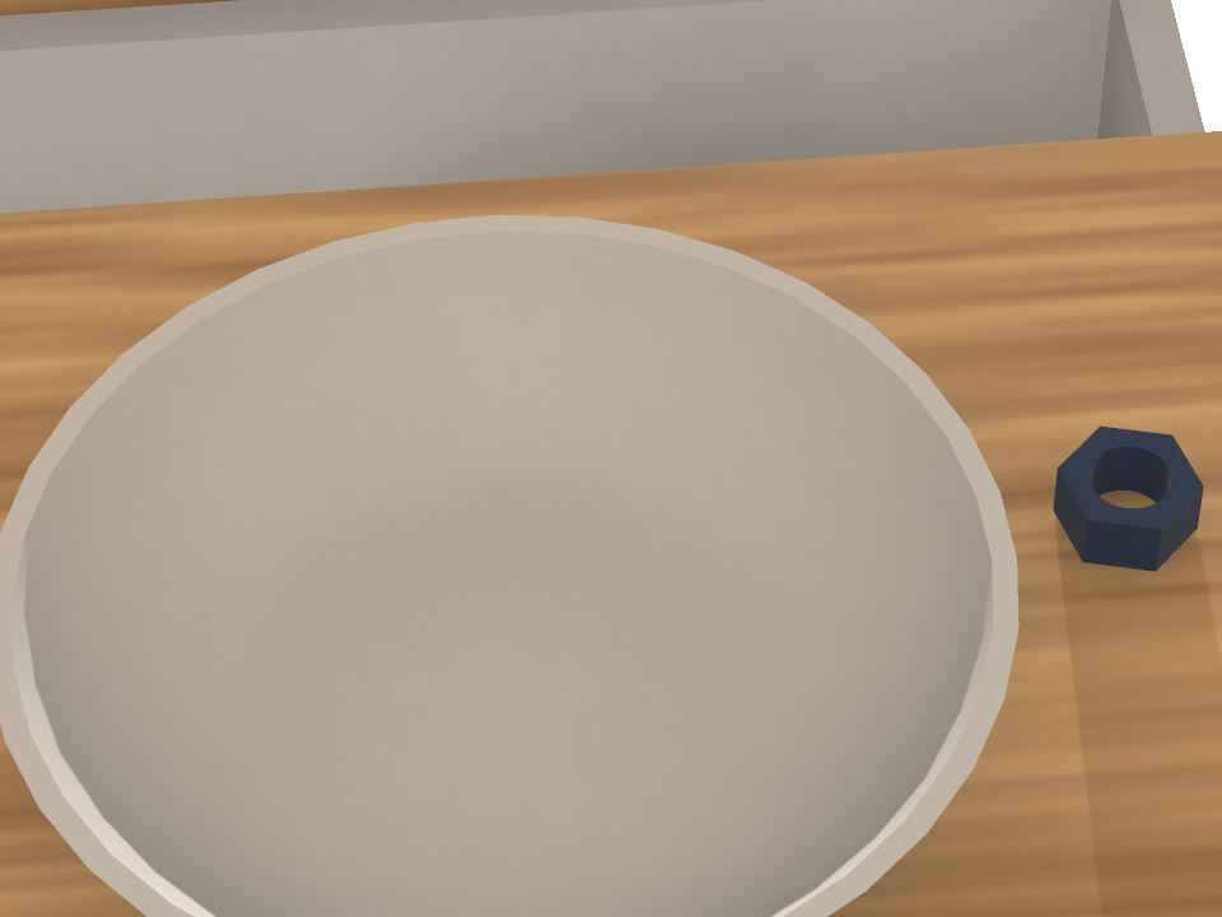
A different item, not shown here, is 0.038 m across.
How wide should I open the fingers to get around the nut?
0.018 m
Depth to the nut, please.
0.491 m
